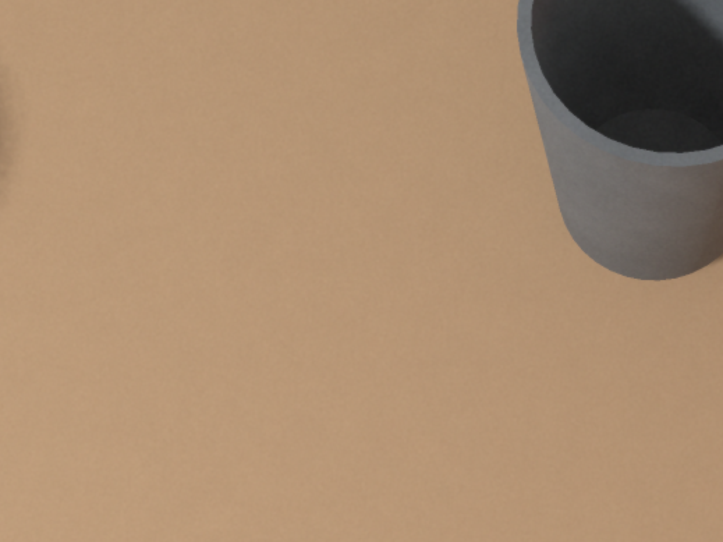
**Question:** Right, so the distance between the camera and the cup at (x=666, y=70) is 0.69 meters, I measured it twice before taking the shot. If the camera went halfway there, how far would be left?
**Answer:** 0.345 meters

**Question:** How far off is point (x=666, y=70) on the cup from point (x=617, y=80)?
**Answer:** 0.012 meters

